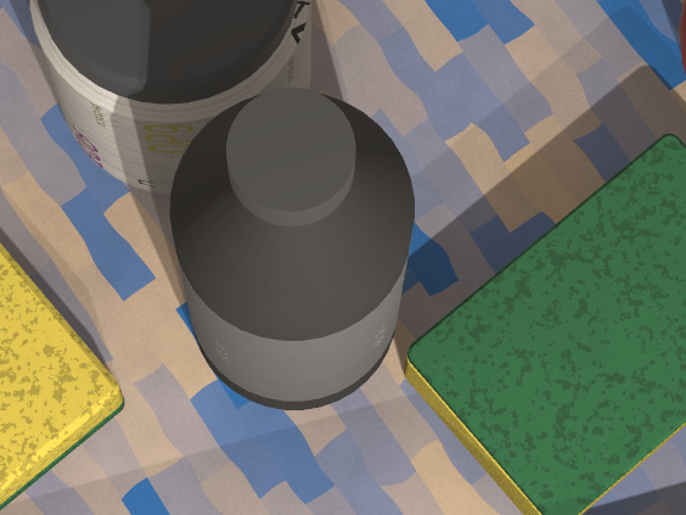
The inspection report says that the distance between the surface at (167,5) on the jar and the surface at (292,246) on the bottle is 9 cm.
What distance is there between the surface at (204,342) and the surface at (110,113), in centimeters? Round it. approx. 7 cm
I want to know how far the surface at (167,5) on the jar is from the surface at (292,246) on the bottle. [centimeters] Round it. 9 cm
